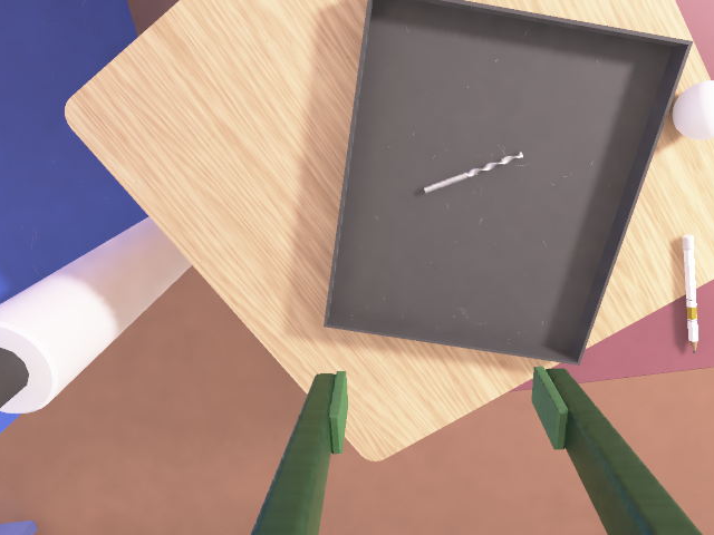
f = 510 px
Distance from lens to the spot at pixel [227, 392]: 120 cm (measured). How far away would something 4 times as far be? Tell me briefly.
That comes to 480 cm.
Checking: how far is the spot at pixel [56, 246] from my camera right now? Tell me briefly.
64.8 cm from the camera.
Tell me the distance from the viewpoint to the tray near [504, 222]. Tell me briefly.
It's 36.4 cm away.
